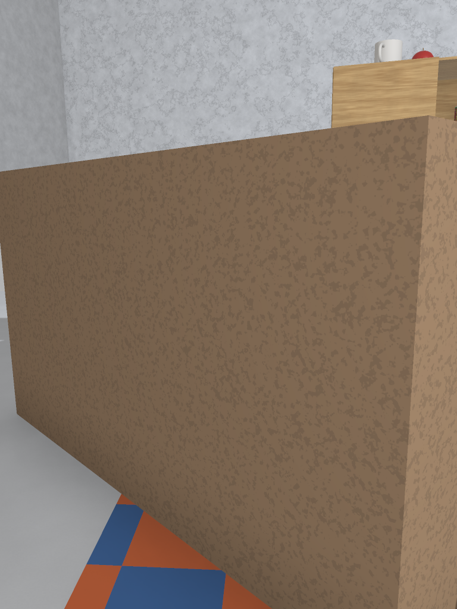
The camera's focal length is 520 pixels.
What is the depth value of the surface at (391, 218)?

Looks like 13.5 cm.

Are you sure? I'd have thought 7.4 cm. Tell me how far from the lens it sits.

About 13.5 cm from the camera.

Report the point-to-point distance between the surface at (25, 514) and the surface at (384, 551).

Looks like 18.1 cm.

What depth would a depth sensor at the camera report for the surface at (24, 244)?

It's roughly 31.9 cm from the lens.

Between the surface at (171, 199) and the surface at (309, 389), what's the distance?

My estimate is 9.3 cm.

